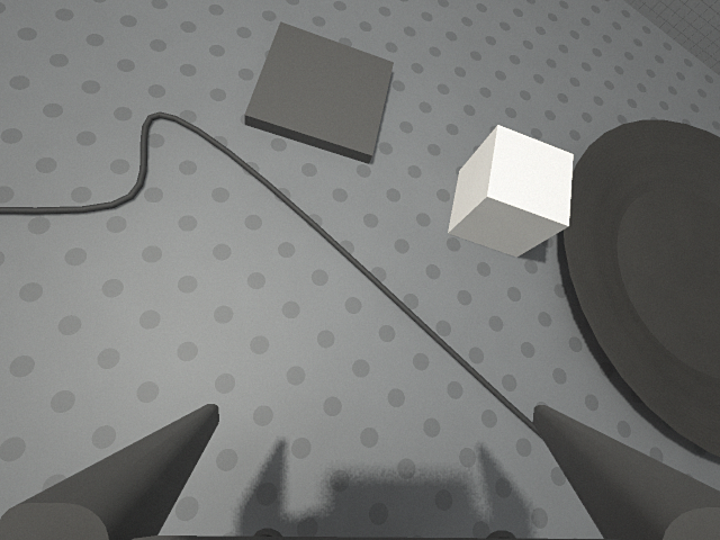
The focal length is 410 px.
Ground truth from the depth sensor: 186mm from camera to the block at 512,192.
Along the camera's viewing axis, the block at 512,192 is 186mm out.
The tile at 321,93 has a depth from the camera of 221mm.
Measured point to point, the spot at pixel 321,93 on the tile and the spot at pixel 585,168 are 160mm apart.
